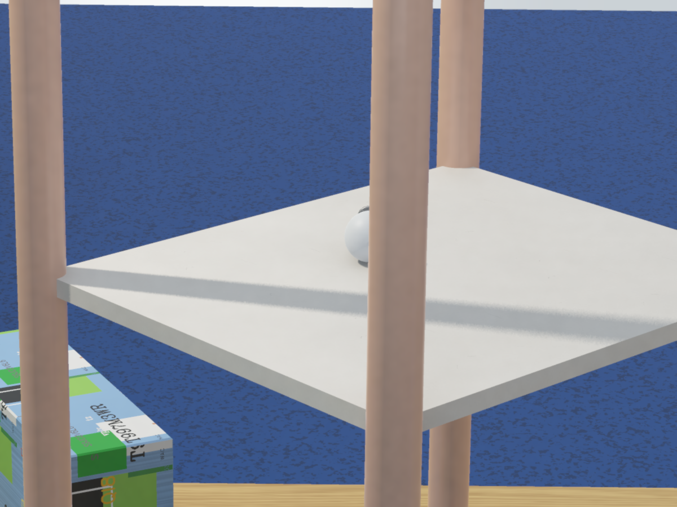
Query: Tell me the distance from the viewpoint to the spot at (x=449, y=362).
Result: 974 millimetres
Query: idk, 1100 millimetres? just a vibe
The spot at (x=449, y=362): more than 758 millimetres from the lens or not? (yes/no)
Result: yes
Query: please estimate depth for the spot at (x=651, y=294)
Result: 1050 millimetres
